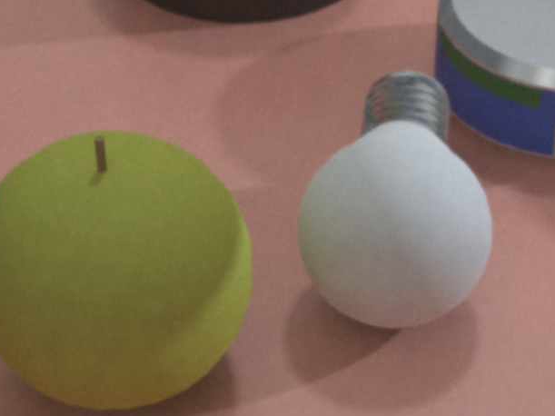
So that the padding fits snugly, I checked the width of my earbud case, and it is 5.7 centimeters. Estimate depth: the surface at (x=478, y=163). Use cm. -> about 56 centimeters
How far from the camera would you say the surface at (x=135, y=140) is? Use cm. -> about 47 centimeters
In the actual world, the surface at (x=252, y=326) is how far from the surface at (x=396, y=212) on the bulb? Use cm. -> about 6 centimeters
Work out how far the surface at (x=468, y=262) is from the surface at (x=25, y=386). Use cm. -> about 13 centimeters
